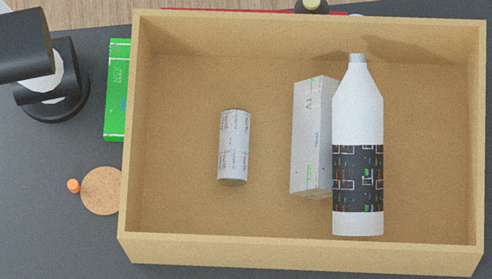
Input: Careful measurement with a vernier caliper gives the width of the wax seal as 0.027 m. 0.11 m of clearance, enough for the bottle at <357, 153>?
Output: Yes.
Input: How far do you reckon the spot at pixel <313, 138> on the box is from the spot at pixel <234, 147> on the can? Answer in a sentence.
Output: The vector from the spot at pixel <313, 138> on the box to the spot at pixel <234, 147> on the can has a length of 0.14 m.
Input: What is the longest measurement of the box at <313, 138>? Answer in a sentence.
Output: The overall length of the box at <313, 138> works out to 0.22 m.
